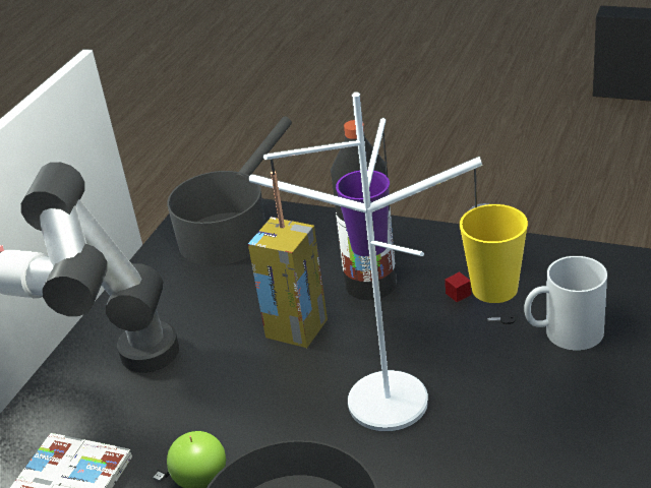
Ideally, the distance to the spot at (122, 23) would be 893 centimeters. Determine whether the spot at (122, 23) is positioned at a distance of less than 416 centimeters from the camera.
no
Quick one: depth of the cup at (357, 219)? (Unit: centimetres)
about 151 centimeters
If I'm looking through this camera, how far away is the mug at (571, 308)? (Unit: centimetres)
about 159 centimeters
